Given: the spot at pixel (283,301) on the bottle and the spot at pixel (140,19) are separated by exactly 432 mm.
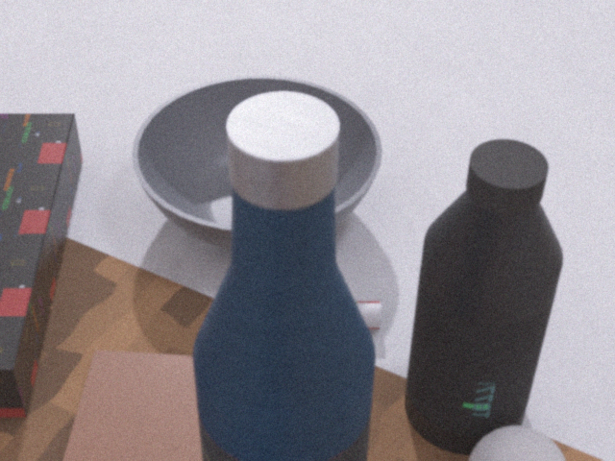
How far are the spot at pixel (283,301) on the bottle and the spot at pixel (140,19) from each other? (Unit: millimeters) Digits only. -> 432
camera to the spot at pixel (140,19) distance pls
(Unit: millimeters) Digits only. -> 655
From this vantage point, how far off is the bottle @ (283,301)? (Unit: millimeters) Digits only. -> 263
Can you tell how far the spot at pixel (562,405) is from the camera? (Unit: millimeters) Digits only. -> 436
